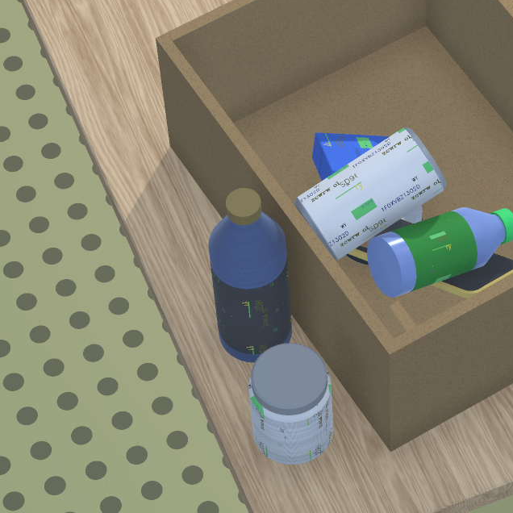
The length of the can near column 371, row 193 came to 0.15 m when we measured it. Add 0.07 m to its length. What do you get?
0.22 m
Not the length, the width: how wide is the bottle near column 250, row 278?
approx. 0.08 m
